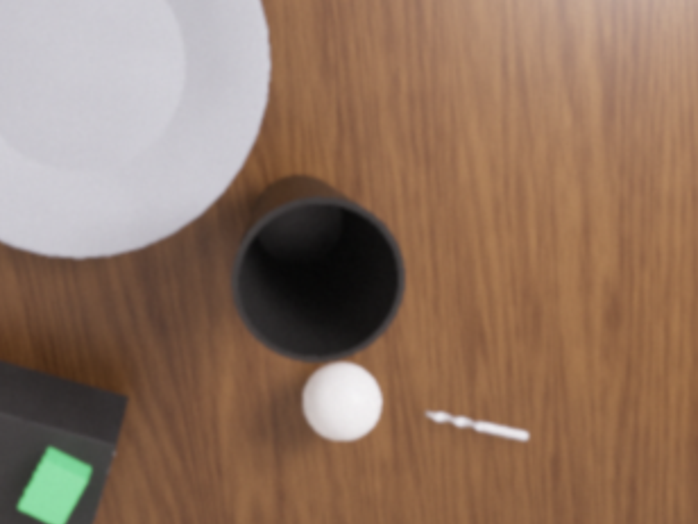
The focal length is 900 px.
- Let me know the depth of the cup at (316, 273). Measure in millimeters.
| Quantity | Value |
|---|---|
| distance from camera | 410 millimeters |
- 410 millimeters.
